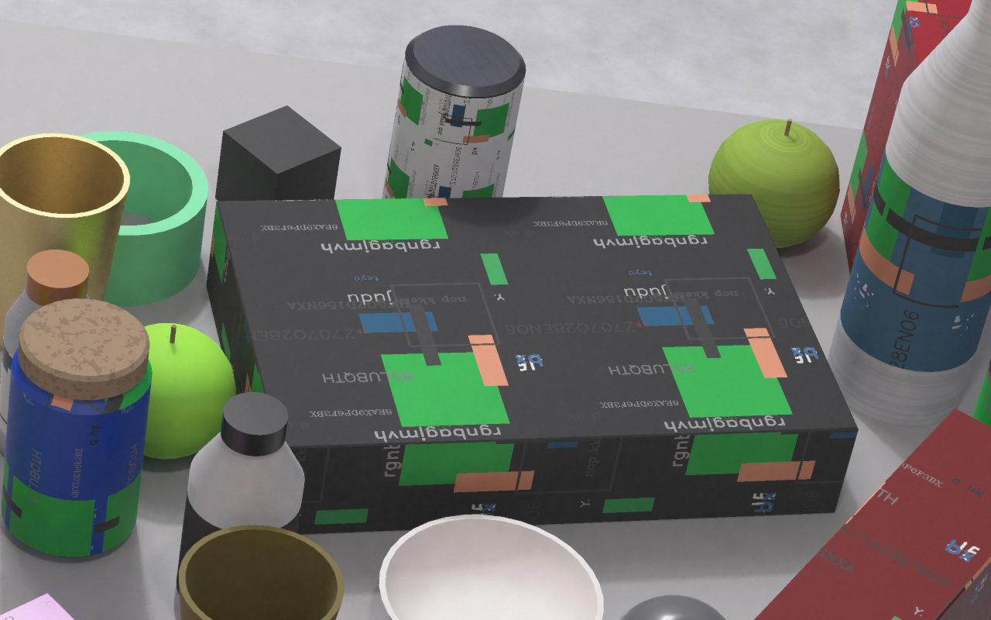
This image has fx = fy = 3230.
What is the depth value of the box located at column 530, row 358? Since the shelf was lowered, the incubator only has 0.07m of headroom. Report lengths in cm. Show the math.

True size ≈ 30.6 cm
Endpoints: (232, 368), (820, 345)
Apparent size = √((820 - 232)² + (368 - 345)²) = 588 px
Depth = focal length × true size / apparent size = 3230 × 30.6 / 588 = 168.1 cm
